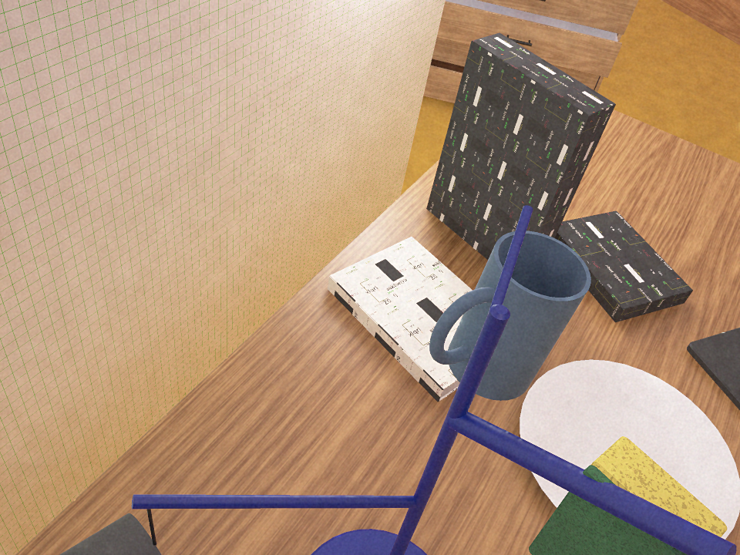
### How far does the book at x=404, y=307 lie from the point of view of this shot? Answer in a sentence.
It's roughly 34.1 inches from the lens.

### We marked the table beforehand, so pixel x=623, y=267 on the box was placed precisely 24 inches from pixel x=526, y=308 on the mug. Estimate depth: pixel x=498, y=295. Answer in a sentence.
The camera is 15.1 inches from pixel x=498, y=295.

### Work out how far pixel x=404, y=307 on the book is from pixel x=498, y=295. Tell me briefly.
Straight line: 19.3 inches.

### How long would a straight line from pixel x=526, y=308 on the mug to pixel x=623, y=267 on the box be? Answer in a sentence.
I get 24 inches.

